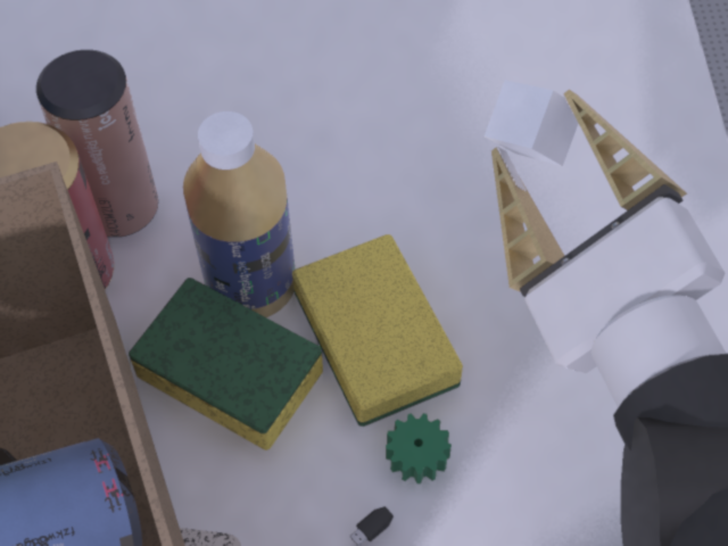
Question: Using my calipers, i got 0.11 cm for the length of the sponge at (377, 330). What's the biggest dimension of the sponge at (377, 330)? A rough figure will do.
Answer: About 0.11 metres, going by the photo. Is 0.11 cm a typo?

